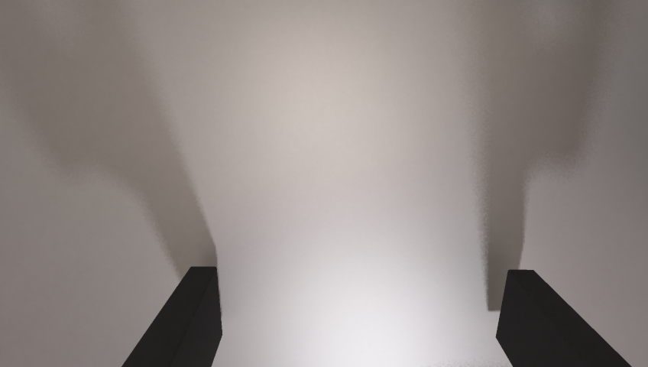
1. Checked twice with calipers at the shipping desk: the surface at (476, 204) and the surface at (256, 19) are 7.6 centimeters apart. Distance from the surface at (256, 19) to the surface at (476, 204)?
It comes to 7.6 centimeters.
